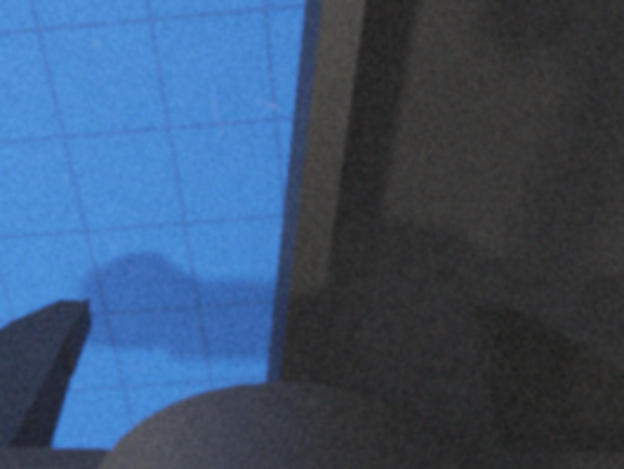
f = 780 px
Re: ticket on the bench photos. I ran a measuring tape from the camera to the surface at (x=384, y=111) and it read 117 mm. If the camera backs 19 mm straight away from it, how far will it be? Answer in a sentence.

Going by the figure you gave, it's 136 mm.

